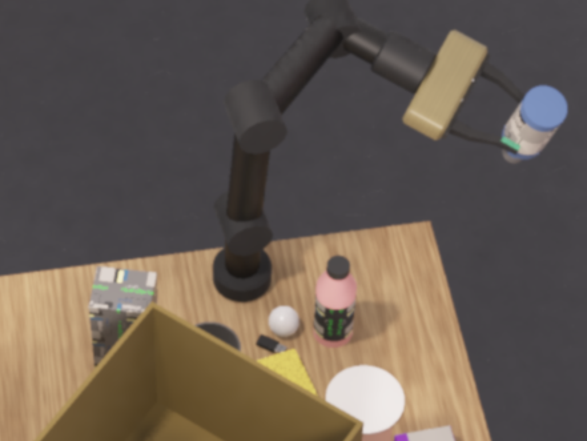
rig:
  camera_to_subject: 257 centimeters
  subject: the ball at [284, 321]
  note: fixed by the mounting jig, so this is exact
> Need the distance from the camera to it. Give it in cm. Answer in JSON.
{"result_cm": 257}
